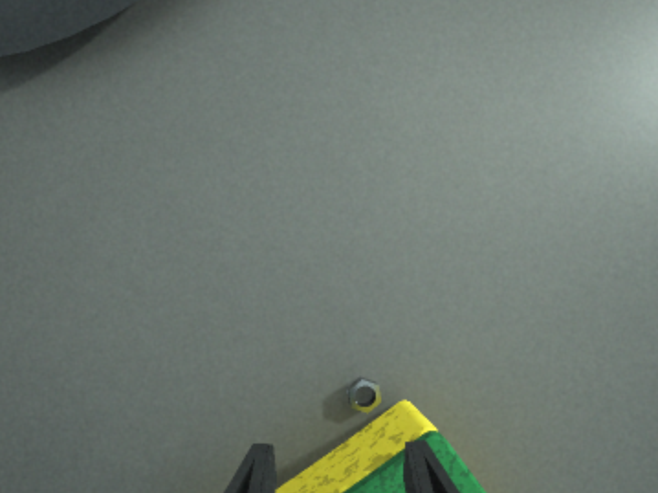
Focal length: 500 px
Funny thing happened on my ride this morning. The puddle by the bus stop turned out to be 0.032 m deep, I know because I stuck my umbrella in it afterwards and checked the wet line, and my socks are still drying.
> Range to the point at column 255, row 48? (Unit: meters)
0.16
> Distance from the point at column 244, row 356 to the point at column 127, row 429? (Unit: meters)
0.048
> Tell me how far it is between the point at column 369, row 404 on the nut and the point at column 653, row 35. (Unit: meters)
0.192
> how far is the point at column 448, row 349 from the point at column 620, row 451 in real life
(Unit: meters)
0.088
